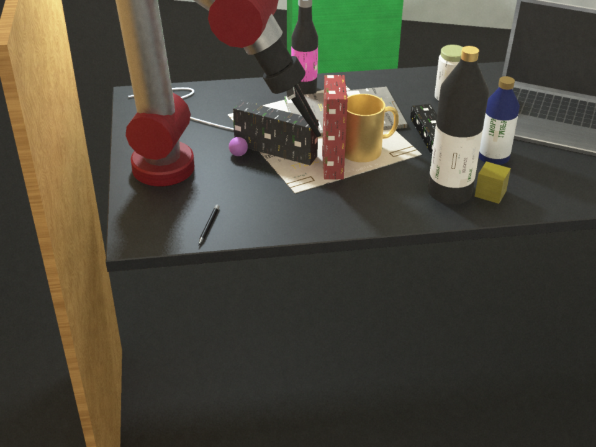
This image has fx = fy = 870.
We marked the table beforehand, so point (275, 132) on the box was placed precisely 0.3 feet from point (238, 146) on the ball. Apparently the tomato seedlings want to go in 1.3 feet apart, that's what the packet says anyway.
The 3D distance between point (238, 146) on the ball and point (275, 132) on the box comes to 0.3 feet.
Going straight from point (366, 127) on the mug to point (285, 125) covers 0.6 feet.
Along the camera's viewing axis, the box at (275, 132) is 6.4 feet out.
